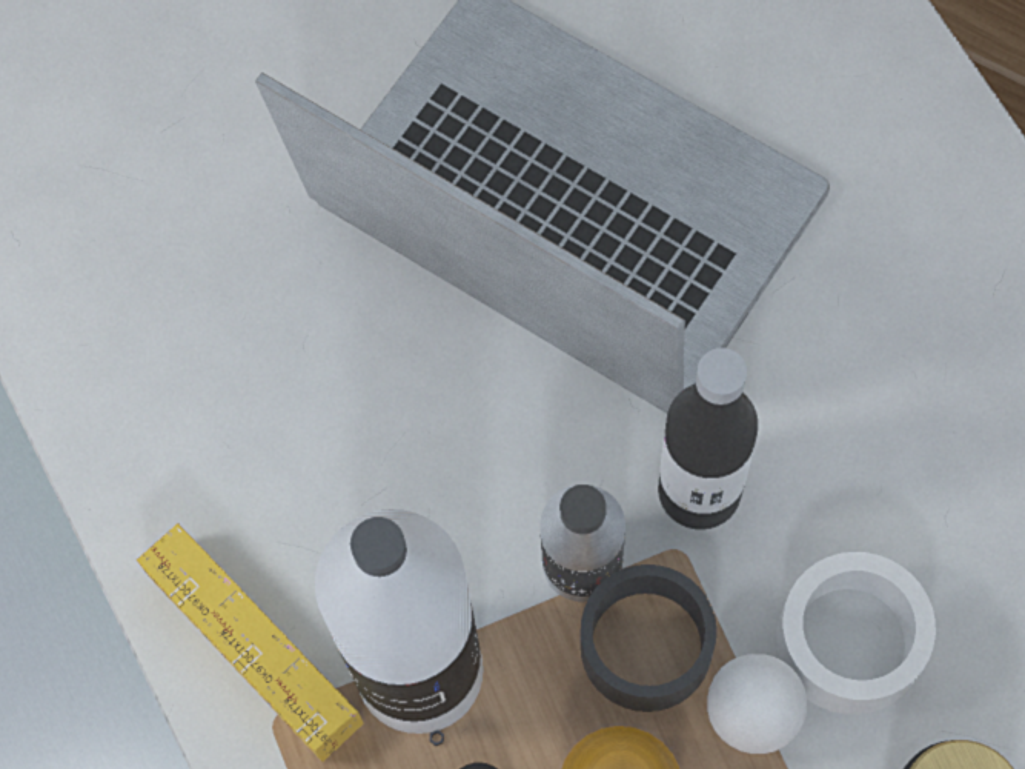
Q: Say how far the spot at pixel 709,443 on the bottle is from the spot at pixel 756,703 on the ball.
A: Roughly 0.18 metres.
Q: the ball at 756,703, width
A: 0.06 metres, roughly.
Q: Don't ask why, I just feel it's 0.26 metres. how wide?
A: I'd put it at 0.06 metres.
